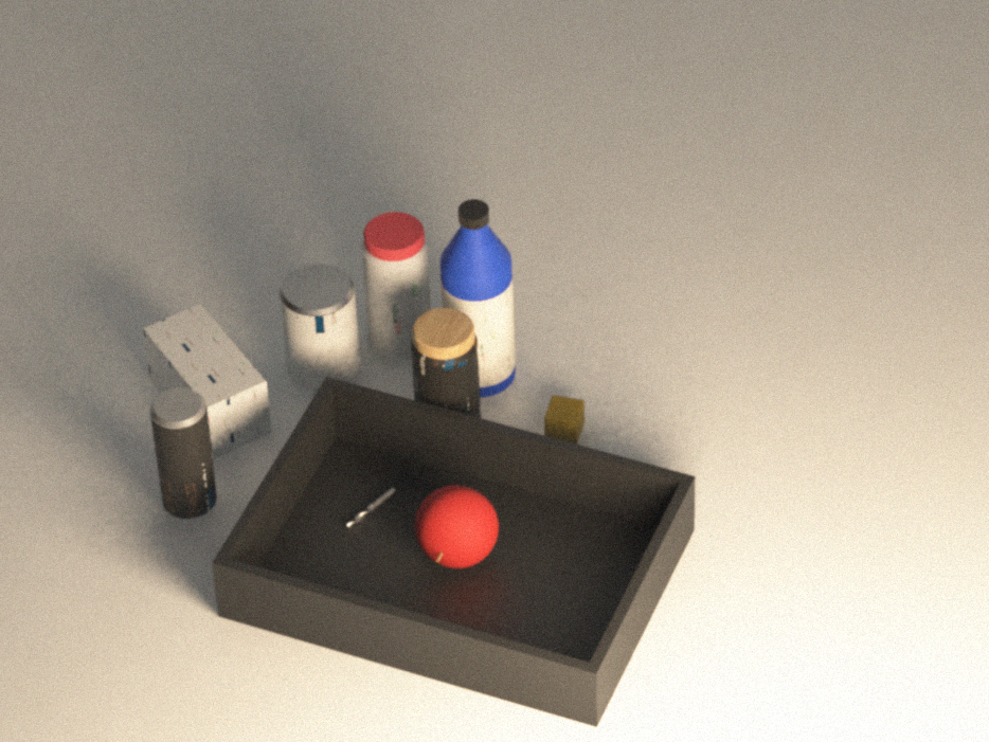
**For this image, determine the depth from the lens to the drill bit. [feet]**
12 ft.

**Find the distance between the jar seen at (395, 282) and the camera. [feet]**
12 ft.

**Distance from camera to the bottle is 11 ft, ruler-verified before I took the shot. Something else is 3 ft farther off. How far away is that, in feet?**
14 ft.

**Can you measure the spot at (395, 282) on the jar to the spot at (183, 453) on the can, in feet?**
1 ft.

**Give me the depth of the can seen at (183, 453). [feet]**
11 ft.

